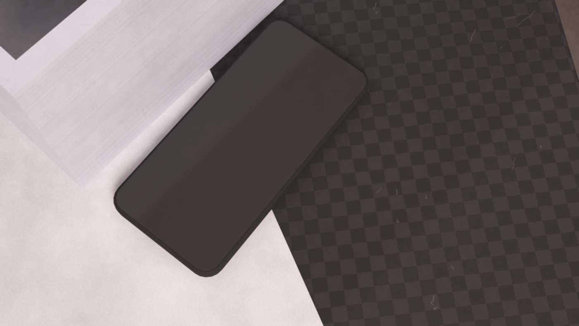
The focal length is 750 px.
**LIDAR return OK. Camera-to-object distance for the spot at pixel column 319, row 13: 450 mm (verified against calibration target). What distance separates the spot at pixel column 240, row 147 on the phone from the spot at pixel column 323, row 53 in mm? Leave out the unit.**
74

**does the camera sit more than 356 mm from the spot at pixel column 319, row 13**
yes

